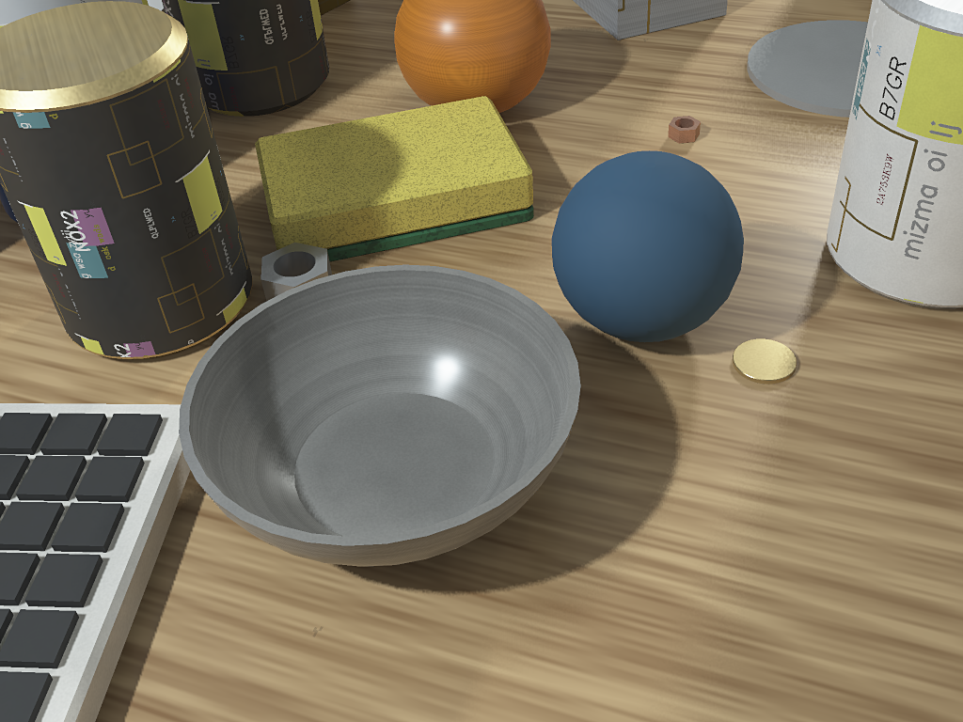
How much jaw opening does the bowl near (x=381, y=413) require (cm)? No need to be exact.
12
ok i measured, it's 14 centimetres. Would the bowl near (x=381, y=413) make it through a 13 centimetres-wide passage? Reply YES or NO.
NO
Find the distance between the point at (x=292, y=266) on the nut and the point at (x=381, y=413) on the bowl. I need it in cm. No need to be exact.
11
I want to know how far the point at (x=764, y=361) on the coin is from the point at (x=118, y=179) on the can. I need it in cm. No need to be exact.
27
